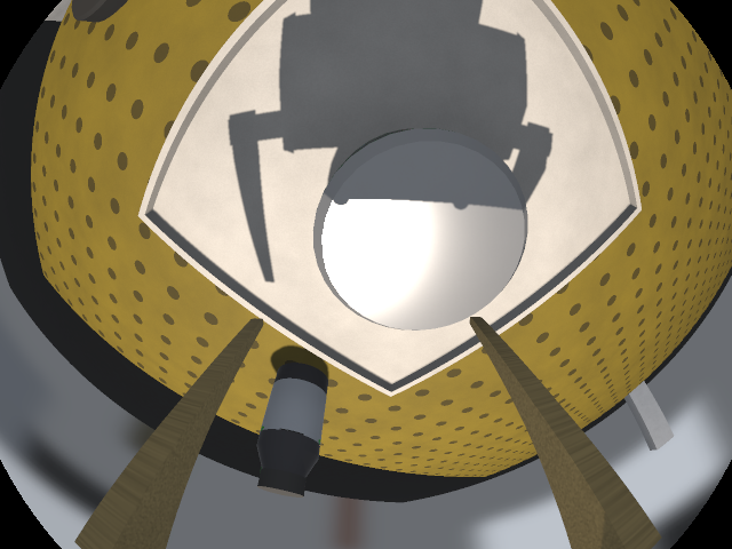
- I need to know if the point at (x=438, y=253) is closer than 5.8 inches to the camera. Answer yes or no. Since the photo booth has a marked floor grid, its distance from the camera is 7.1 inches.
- no
